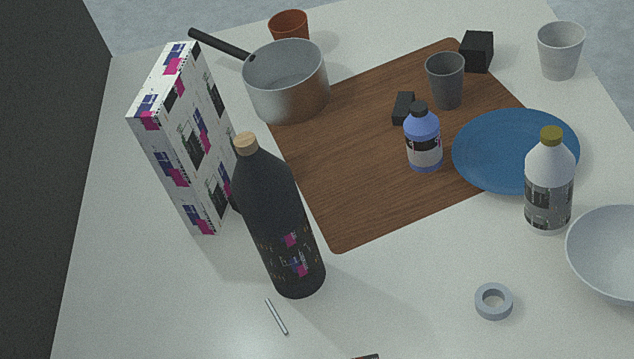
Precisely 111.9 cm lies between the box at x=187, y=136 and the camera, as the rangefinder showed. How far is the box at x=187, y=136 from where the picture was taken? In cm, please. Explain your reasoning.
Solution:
Depth = 111.9 cm (your figure)
No estimate is needed, so the answer is 111.9 cm.
